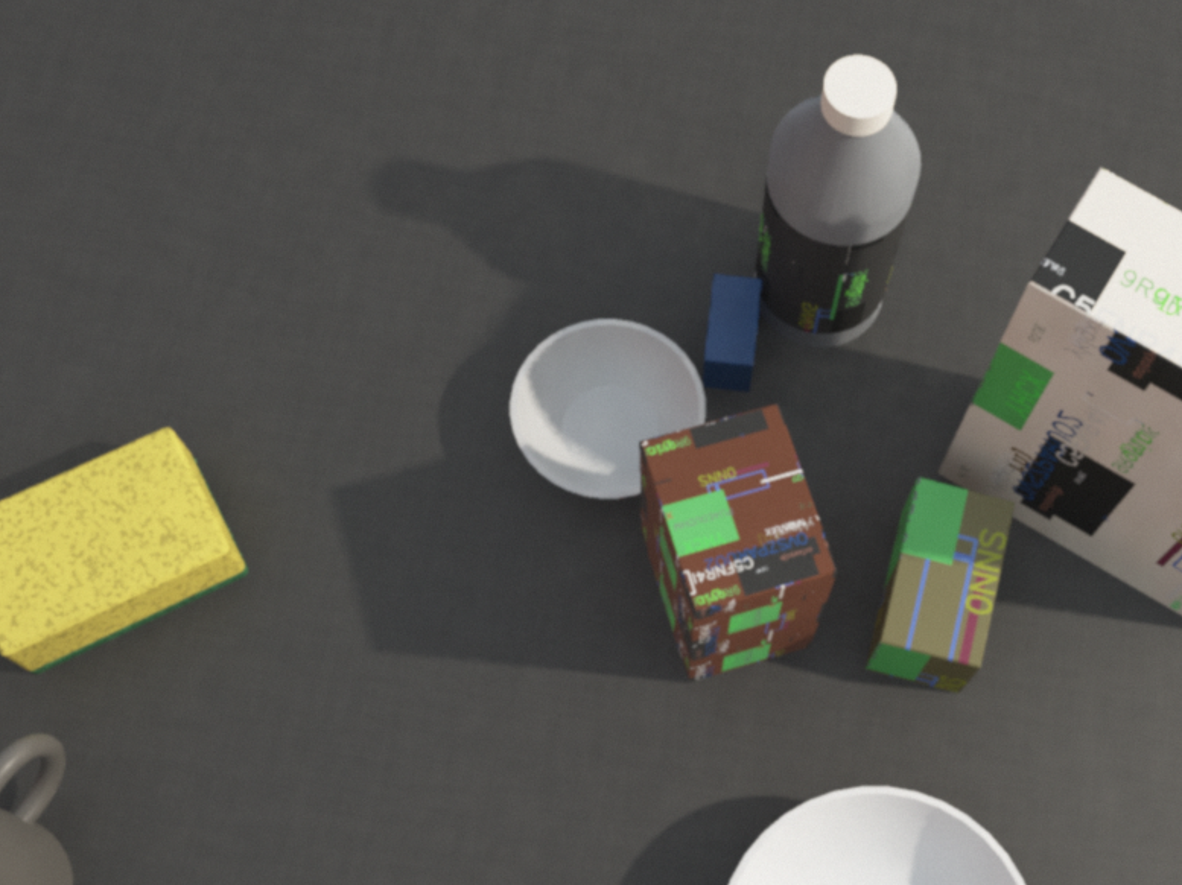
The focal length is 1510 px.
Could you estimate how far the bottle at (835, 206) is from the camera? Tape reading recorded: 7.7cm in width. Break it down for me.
Actual size = 7.7 cm (your figure)
Edges: (764, 191), (909, 210)
Apparent size = √((909 − 764)² + (210 − 191)²) = 146 px
Depth = focal length × actual size / apparent size = 1510 × 7.7 / 146 = 79.6 cm
